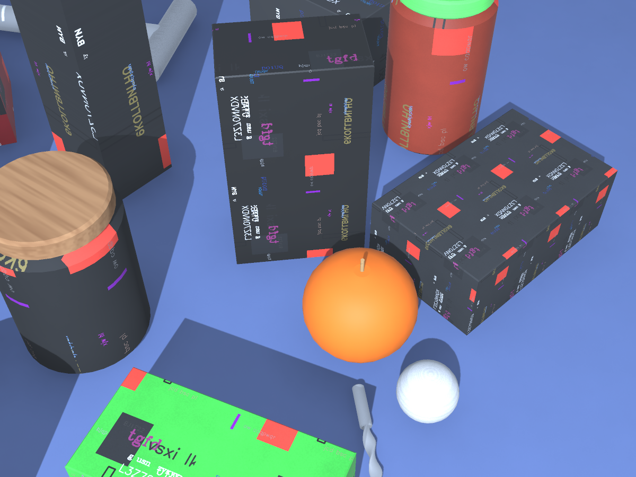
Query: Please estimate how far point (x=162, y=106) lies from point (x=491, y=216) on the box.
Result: 33.4 centimetres
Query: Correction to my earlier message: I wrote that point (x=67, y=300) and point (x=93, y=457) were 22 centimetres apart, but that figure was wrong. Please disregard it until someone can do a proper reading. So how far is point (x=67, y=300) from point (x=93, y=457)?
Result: 10.4 centimetres
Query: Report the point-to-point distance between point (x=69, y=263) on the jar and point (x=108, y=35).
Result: 18.3 centimetres
